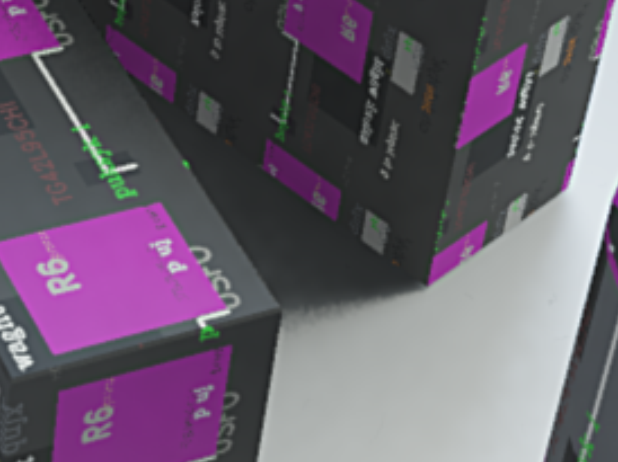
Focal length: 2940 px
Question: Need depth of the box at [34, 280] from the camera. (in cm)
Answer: Approximately 60.8 centimetres.

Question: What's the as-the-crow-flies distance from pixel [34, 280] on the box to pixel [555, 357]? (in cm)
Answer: Approximately 15.9 centimetres.

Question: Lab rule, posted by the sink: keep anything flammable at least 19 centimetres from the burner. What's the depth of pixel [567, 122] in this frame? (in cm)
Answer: Approximately 73.4 centimetres.

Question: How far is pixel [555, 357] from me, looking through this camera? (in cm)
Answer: Approximately 71.4 centimetres.

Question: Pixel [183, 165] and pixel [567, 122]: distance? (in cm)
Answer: Approximately 13.3 centimetres.

